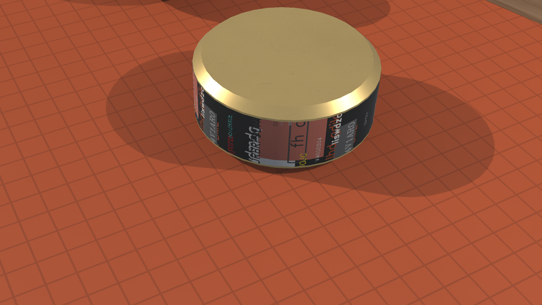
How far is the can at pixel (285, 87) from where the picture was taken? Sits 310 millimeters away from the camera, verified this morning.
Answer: 310 millimeters
